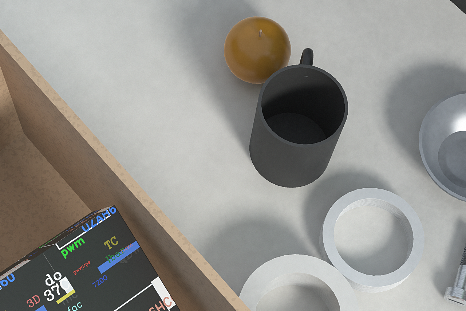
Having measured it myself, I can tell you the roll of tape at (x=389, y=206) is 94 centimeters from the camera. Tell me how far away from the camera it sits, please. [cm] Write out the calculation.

Distance from the camera ~ 94.0 cm (as stated)
Answer: 94.0 cm
